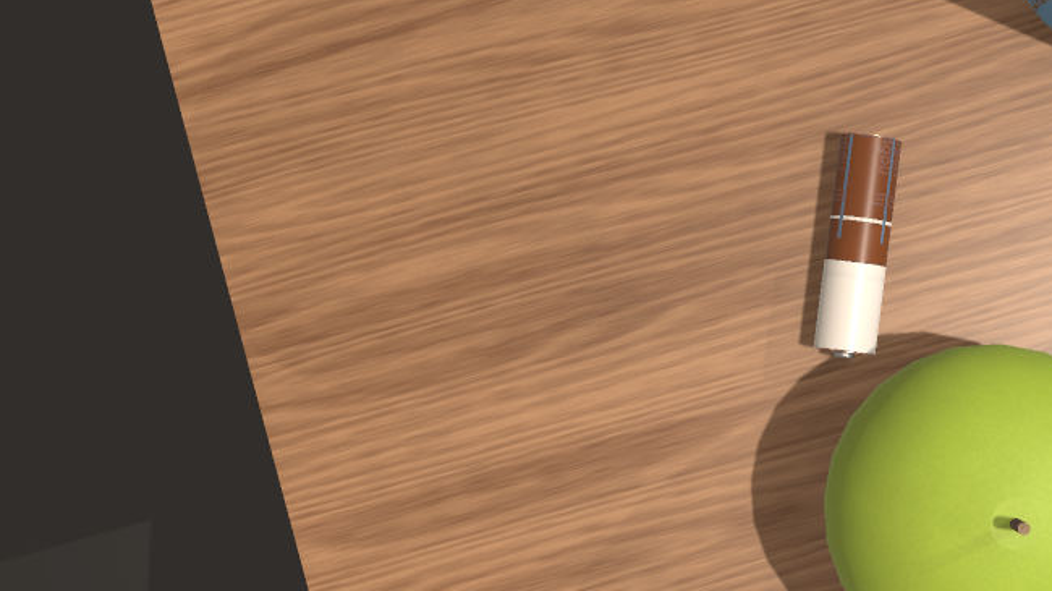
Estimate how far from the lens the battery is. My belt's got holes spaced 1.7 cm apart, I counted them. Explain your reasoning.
Physical size ~ 5.1 cm
Edge pixels: (843, 357), (871, 135)
Size in the image = sqrt((871 - 843)**2 + (357 - 135)**2) = 224 px
Focal length ~ 2200 px
Depth = focal length * physical size / size in the image = 2200 * 5.1 / 224 = 50.1 cm
